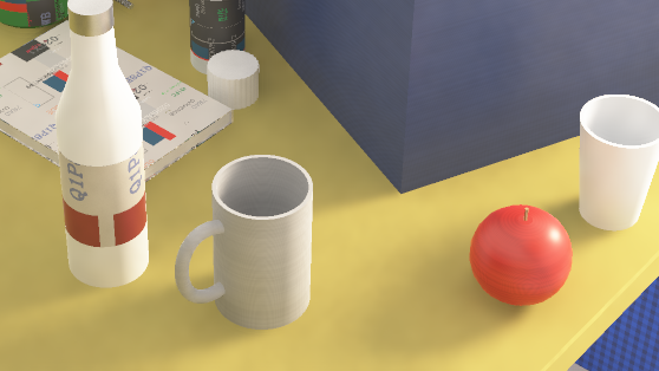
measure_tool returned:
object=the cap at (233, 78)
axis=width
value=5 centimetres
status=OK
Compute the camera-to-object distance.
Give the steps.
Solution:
Actual span = 5.0 cm (your figure)
Edge pixels: (208, 79), (258, 79)
Apparent span = 258 - 208 = 50 px
Focal length ≈ 1600 px
Depth = focal length * actual span / apparent span = 1600 * 5.0 / 50 = 160.0 cm
